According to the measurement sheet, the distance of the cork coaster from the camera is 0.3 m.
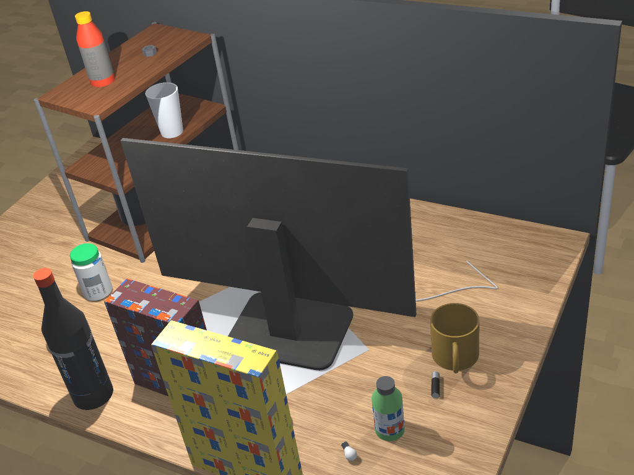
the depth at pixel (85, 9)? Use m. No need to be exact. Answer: approximately 2.1 m
